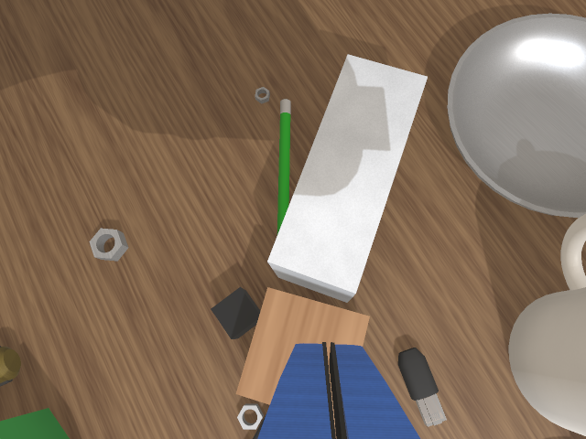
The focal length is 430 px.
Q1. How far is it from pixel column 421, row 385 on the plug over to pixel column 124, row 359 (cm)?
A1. 18

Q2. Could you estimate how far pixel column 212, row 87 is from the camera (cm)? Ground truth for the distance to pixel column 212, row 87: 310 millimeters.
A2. 31

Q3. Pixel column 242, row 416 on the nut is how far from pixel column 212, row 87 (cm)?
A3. 22.1

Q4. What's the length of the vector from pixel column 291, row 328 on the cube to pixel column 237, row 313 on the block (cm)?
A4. 4.7

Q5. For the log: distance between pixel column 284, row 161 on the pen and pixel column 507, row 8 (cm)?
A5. 20.3

